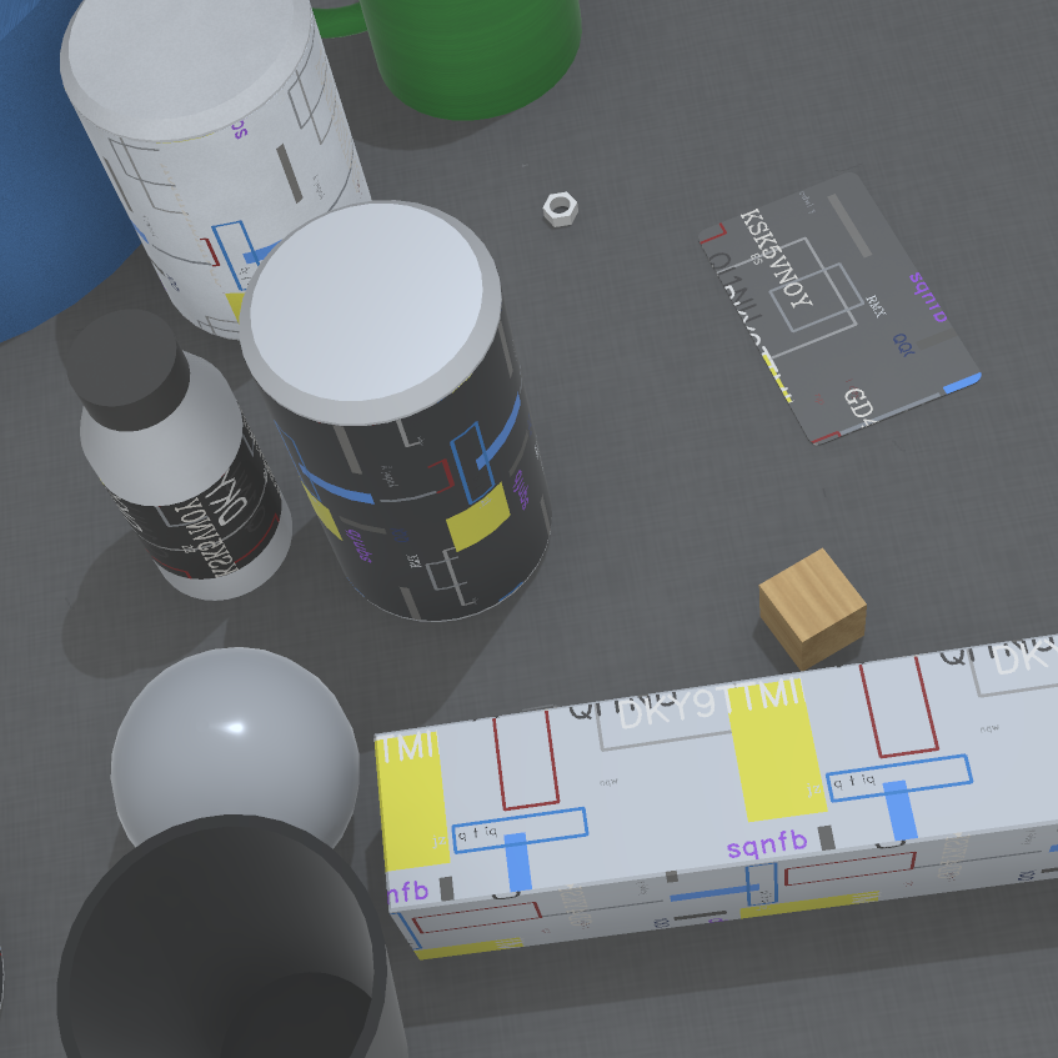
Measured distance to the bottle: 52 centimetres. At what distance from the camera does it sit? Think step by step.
Distance = 52.0 cm (given)
Answer: 52.0 cm
